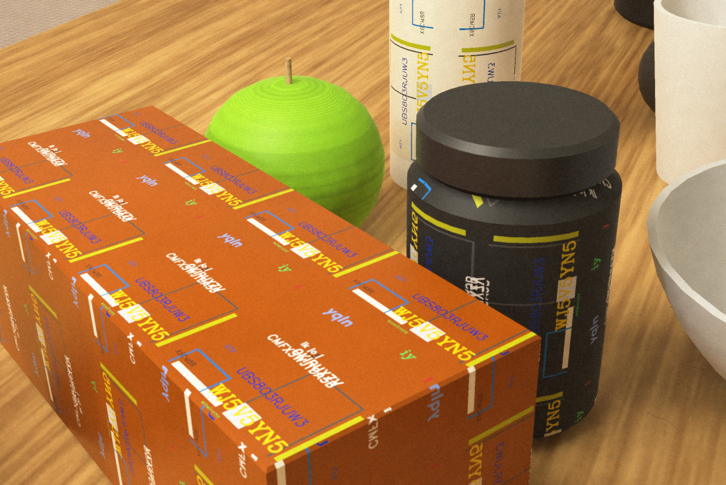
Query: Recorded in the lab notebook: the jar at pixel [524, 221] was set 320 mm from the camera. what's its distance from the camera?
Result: It's 320 mm away.
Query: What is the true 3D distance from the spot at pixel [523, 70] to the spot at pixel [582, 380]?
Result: Straight line: 431 mm.
